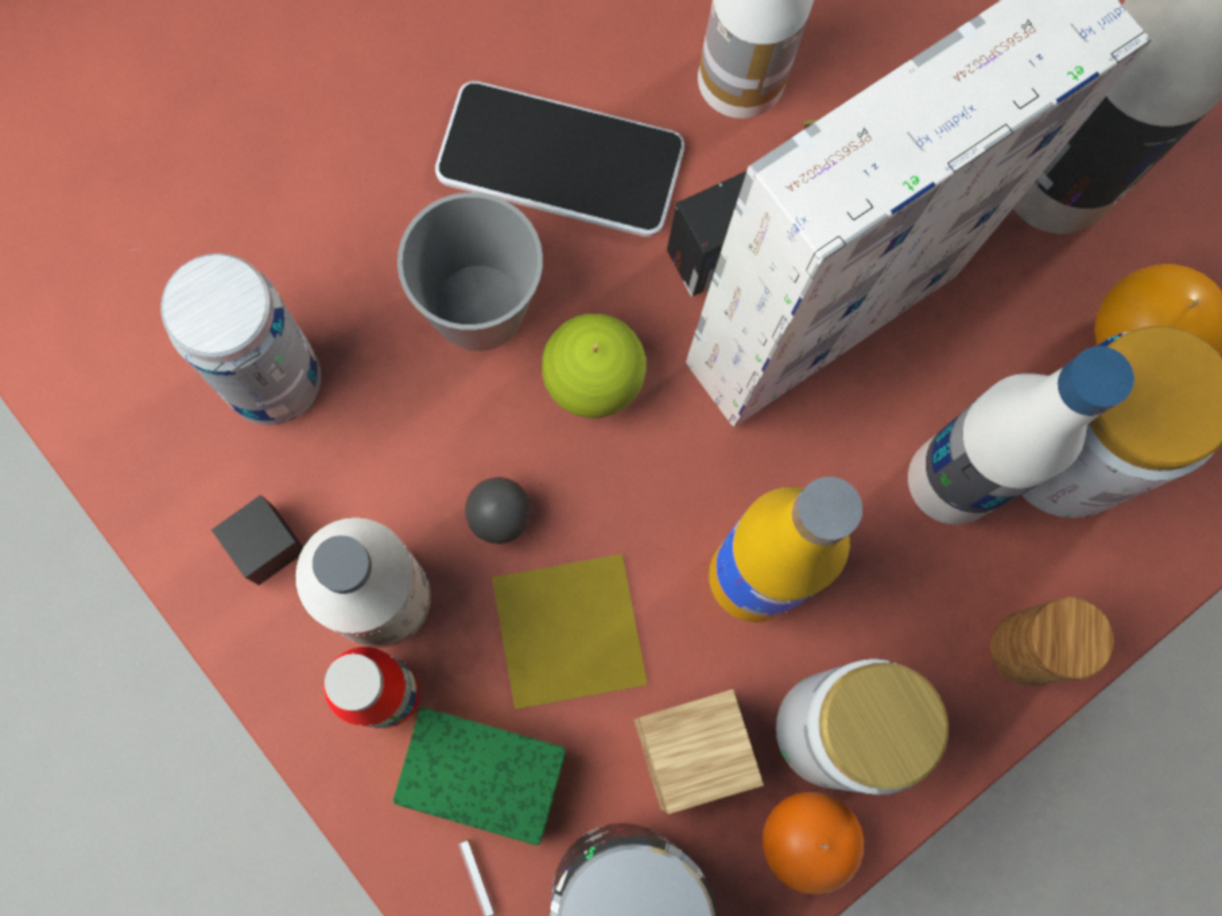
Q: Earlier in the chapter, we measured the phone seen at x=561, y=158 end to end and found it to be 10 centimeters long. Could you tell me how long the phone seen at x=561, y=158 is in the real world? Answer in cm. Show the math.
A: Physical span: about 10.0 cm (your figure)
So the length is 10.0 cm.
